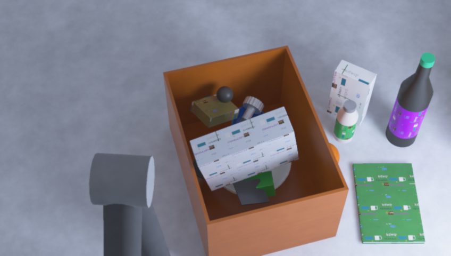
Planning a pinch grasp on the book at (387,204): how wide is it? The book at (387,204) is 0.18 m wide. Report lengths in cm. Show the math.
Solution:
True span = 18.0 cm, as given
There's nothing to calculate: the width is 18.0 cm.
